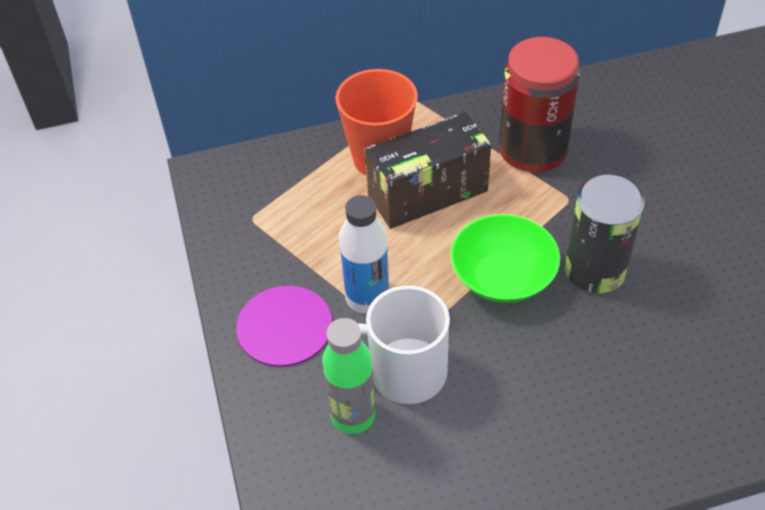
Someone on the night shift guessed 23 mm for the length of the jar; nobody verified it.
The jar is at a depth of 1087 mm.
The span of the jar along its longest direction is 155 mm.
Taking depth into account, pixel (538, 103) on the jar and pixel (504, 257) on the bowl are 172 mm apart.
